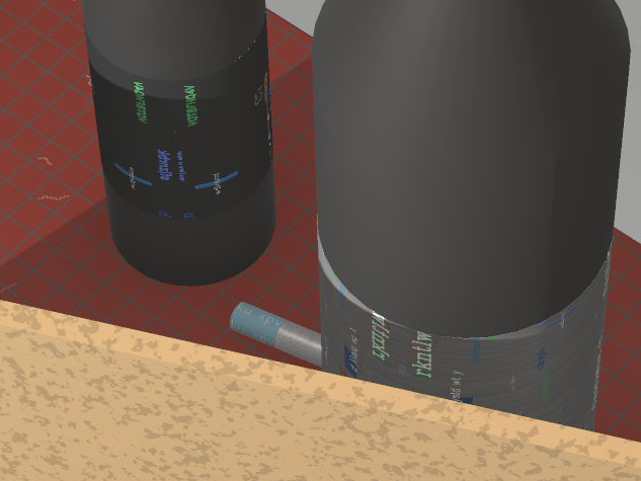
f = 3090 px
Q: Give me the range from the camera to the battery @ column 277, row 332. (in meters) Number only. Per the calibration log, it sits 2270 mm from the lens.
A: 2.27
